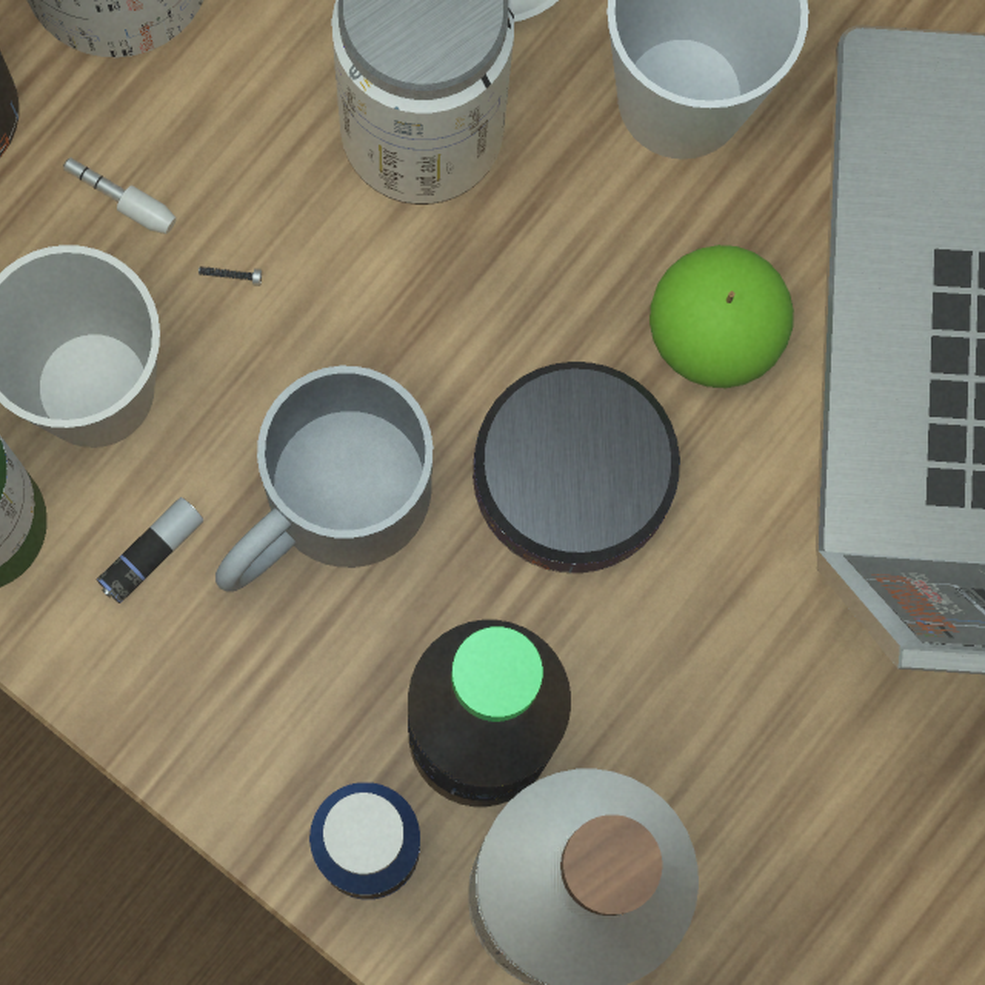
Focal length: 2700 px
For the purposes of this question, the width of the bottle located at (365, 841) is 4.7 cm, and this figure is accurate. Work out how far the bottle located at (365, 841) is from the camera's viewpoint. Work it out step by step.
Actual size ≈ 4.7 cm (your figure)
Endpoints: (310, 841), (419, 841)
Size in pixels = 419 - 310 = 109 px
Distance = focal length × actual size / size in pixels = 2700 × 4.7 / 109 = 116.4 cm
